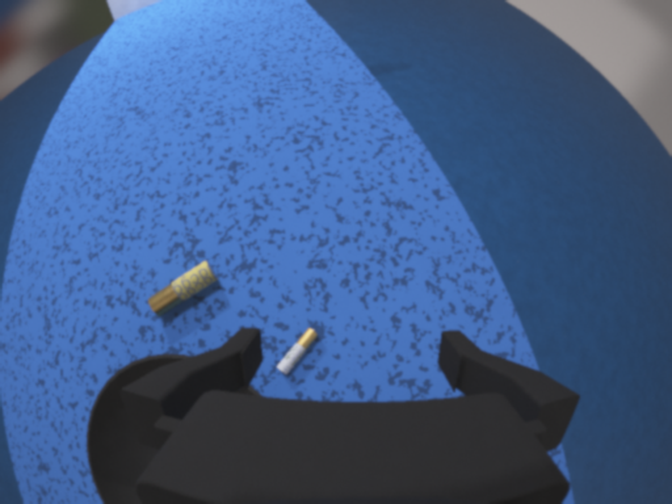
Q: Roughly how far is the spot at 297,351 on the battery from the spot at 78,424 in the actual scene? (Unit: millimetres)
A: Approx. 266 mm
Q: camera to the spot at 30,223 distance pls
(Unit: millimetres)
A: Approx. 288 mm
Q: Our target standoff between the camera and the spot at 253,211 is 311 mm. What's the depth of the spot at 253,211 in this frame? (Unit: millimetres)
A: Approx. 301 mm
